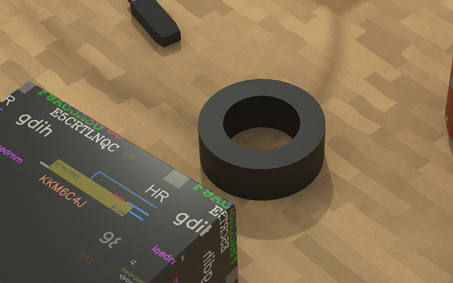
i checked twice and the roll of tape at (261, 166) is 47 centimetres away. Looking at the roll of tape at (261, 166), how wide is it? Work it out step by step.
Depth ≈ 47.0 cm (your figure)
Edge pixels: (198, 139), (324, 139)
Span in the image = 324 − 198 = 126 px
Focal length ≈ 1220 px
Real span = depth × span in the image ÷ focal length = 47.0 × 126 ÷ 1220 = 4.9 cm
